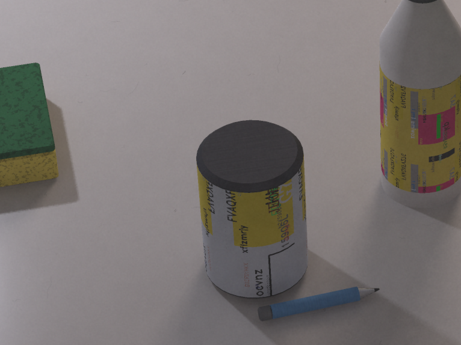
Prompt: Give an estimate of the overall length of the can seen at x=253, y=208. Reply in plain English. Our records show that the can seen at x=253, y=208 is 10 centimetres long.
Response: 10 centimetres.

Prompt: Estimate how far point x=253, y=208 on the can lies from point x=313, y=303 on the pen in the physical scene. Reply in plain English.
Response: I get 7 centimetres.

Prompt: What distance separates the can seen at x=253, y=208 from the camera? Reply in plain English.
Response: It's 126 centimetres away.

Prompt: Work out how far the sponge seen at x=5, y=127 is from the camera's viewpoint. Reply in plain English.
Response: Depth: 139 centimetres.

